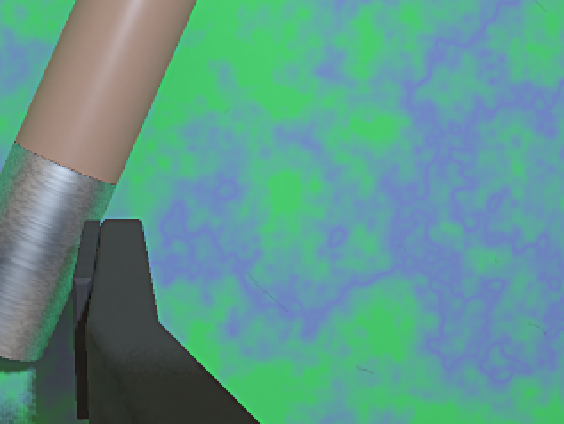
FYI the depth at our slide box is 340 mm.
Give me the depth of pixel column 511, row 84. about 153 mm
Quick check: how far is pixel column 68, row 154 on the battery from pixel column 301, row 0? about 52 mm
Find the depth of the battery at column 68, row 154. about 117 mm
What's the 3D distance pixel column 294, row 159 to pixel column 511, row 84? about 44 mm
